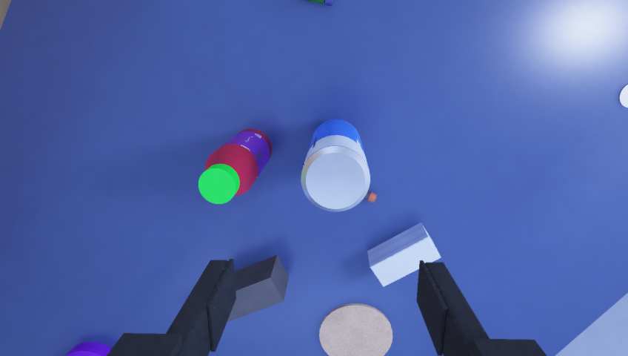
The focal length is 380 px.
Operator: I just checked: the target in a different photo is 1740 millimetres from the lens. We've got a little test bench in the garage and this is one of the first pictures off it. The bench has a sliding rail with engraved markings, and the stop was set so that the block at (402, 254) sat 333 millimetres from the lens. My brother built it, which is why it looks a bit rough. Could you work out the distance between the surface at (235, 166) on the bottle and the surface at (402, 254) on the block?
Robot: About 170 millimetres
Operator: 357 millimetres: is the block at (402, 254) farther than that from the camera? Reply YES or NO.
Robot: NO
